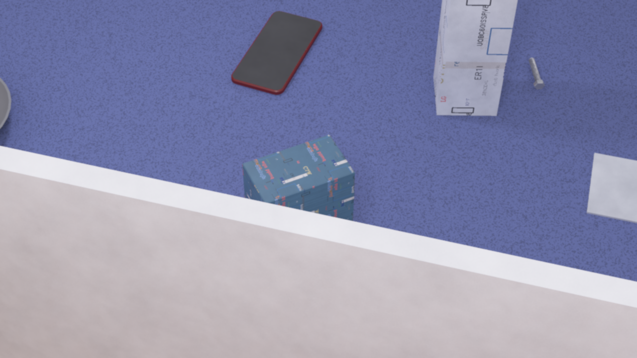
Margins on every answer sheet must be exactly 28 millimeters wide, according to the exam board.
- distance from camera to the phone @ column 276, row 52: 1394 millimeters
